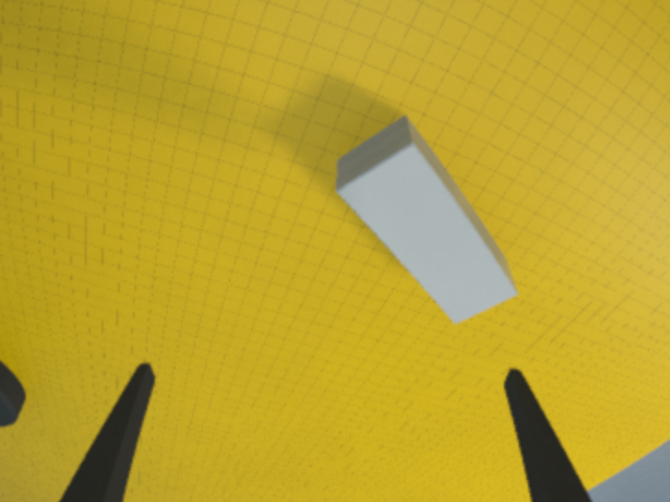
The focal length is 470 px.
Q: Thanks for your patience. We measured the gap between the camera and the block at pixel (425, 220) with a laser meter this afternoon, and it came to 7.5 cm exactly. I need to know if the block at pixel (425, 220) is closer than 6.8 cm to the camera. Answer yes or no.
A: no
